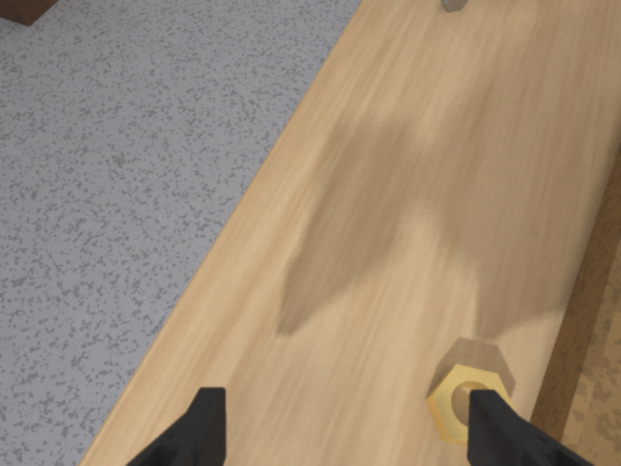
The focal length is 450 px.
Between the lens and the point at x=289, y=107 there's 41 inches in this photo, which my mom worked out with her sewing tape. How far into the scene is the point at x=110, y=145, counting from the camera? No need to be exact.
39 inches from the camera.
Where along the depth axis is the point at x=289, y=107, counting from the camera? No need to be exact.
41 inches.
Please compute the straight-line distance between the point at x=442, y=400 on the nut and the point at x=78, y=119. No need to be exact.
44 inches
